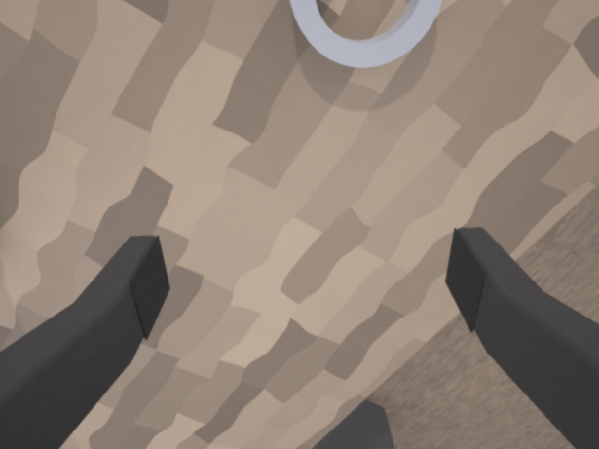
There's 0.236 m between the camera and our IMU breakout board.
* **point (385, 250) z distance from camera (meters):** 0.424
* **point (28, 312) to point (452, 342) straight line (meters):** 1.559
